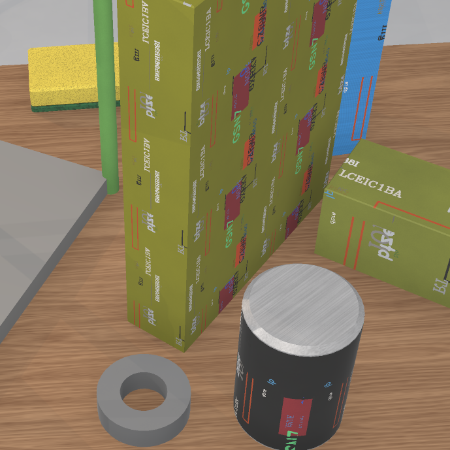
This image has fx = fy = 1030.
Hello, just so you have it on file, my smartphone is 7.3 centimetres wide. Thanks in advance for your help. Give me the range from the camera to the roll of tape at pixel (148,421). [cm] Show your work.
Actual size ~ 6.2 cm
Opposite edges: (96, 400), (190, 400)
Apparent size = 190 - 96 = 94 px
Depth = focal length * actual size / apparent size = 1030 * 6.2 / 94 = 67.9 cm
